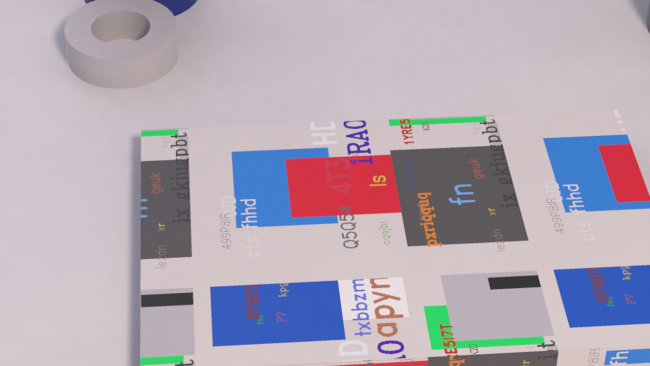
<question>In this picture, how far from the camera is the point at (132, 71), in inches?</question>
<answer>33.3</answer>
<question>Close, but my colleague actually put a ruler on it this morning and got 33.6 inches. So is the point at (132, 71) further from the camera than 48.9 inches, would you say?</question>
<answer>No.</answer>
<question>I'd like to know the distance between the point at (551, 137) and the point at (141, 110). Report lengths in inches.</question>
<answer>8.5</answer>
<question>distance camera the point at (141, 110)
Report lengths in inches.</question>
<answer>33.3</answer>
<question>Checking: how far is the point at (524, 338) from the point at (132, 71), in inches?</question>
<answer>10.9</answer>
